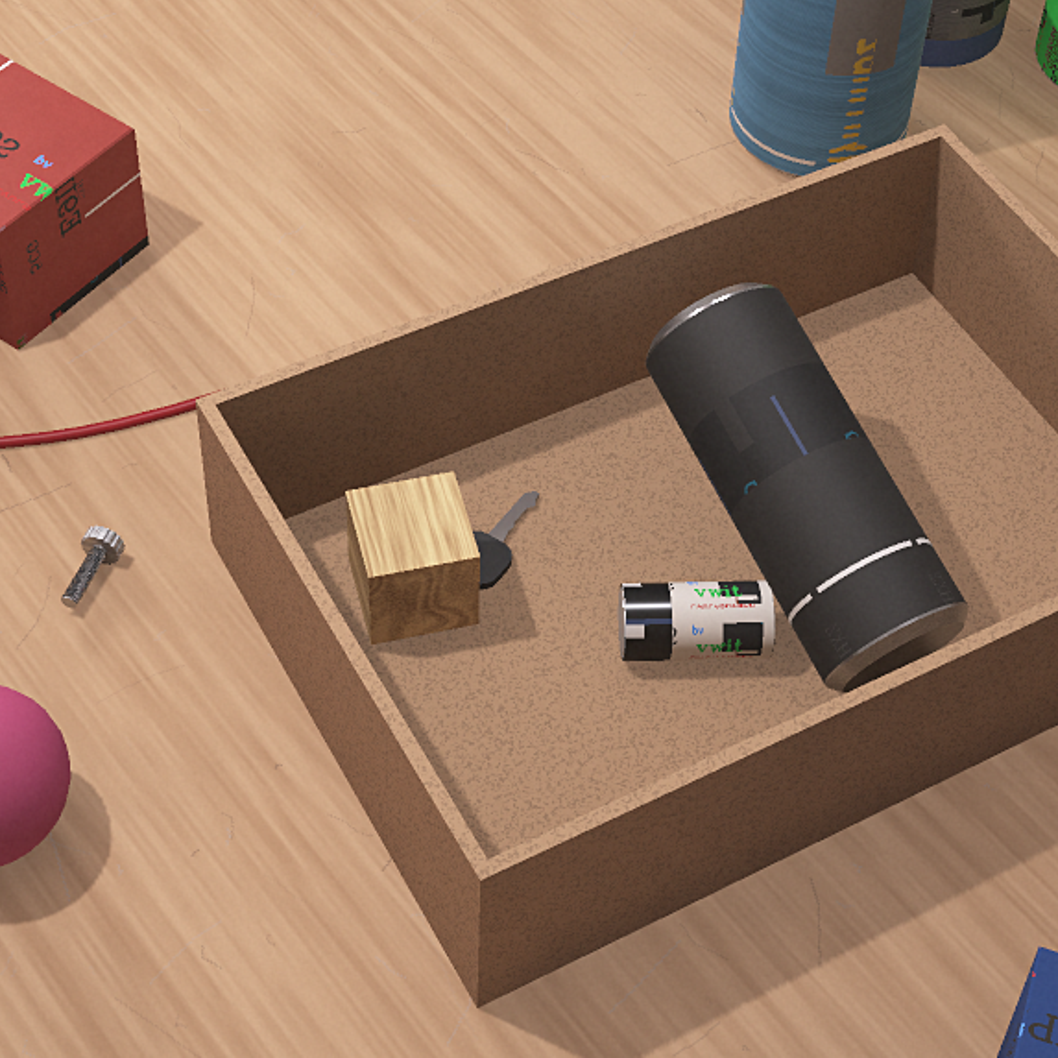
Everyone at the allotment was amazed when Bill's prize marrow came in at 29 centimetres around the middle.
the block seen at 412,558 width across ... 4.2 centimetres.
